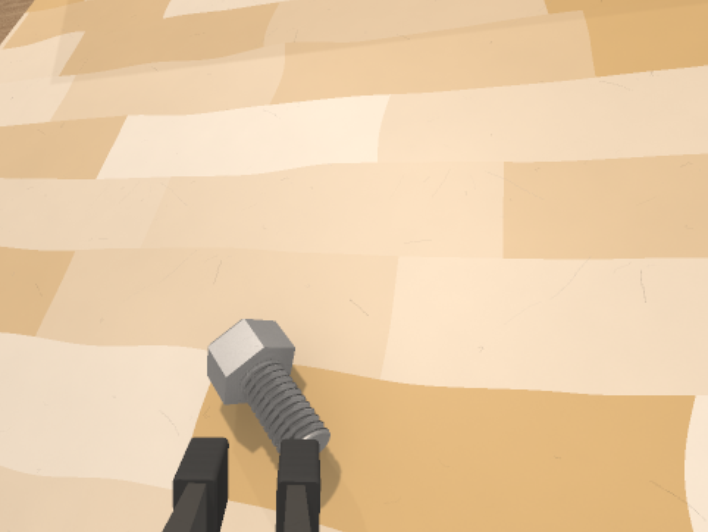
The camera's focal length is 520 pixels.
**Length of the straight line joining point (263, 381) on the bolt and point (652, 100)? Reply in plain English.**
Estimated: 0.222 metres.

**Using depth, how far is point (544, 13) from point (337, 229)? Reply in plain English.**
It's about 0.181 metres.

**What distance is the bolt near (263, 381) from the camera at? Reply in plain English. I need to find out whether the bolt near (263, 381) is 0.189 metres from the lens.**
It's about 0.199 metres away.

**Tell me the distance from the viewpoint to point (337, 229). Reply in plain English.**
Roughly 0.258 metres from the viewpoint.

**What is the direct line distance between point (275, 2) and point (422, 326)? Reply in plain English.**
About 0.29 metres.

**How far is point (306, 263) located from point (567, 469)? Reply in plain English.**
Roughly 0.135 metres in a straight line.

